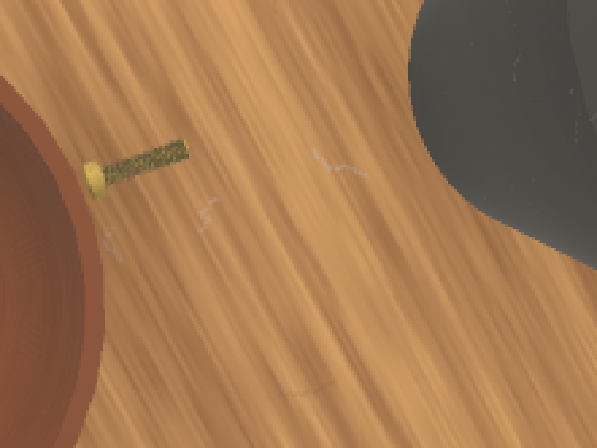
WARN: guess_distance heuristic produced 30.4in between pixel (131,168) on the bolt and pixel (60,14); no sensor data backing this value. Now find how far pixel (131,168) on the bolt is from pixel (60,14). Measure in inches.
About 1.2in apart.

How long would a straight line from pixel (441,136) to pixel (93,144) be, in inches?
It comes to 2.3in.

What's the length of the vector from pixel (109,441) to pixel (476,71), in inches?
My estimate is 3.7in.

